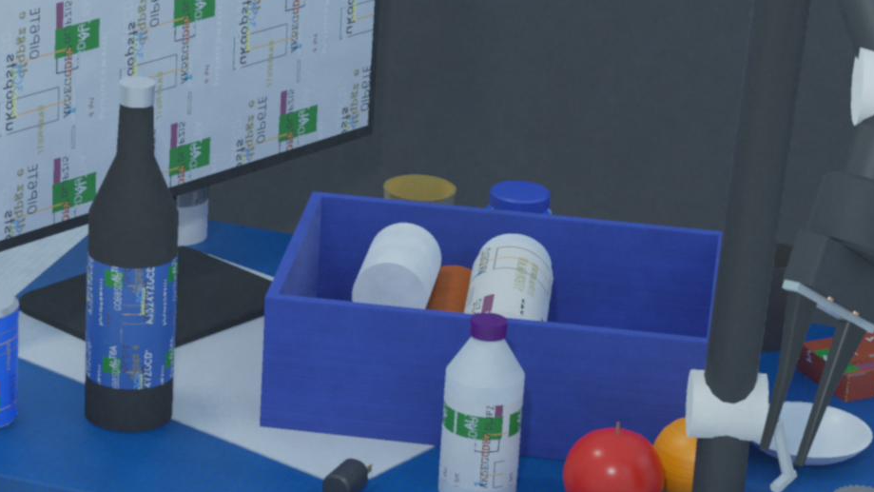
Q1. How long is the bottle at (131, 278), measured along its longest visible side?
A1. It comes to about 1 foot.

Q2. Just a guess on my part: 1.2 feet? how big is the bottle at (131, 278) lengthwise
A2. Roughly 1 foot.

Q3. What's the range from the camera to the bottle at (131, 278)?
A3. Somewhere near 9 feet.

